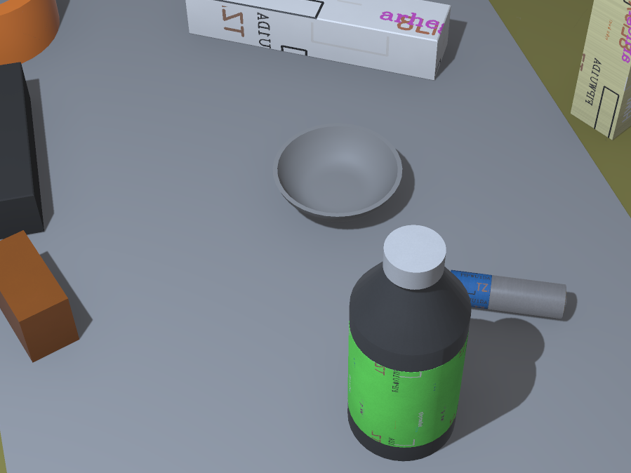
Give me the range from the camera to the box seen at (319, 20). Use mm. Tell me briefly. The box seen at (319, 20) sits about 860 mm away.
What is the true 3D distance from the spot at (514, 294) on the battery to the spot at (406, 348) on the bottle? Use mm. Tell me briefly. Roughly 152 mm in a straight line.
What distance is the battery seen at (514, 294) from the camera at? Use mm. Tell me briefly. Its depth is about 718 mm.
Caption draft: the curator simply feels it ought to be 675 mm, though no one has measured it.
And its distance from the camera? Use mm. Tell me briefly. That's 718 mm.
